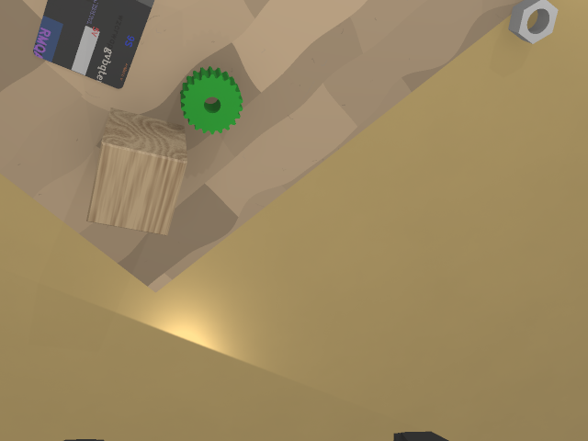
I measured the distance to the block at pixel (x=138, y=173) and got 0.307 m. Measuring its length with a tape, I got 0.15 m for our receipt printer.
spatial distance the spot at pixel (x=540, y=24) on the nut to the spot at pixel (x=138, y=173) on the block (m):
0.289
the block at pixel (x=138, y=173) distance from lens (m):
0.307
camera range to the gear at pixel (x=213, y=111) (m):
0.344
